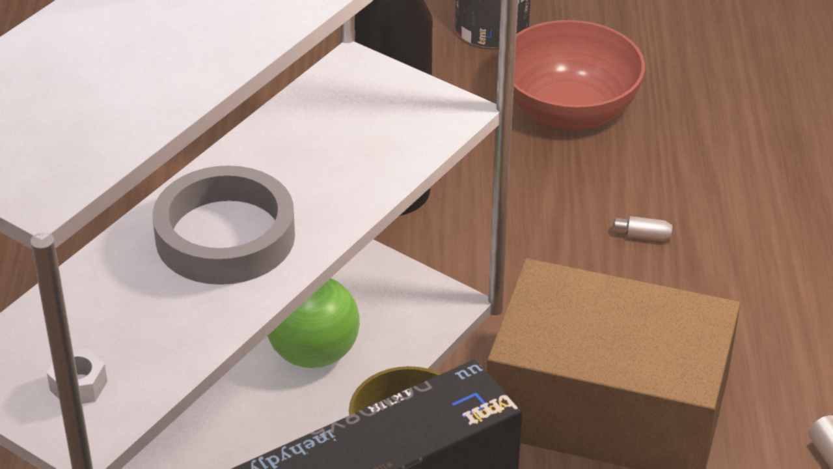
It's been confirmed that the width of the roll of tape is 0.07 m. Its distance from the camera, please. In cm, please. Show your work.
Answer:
True span ≈ 7.0 cm (given)
Edges: (154, 230), (293, 219)
Span in the image = √((293 − 154)² + (230 − 219)²) = 139 px
Focal length ≈ 1860 px
Distance = focal length × true span ÷ span in the image = 1860 × 7.0 ÷ 139 = 93.7 cm
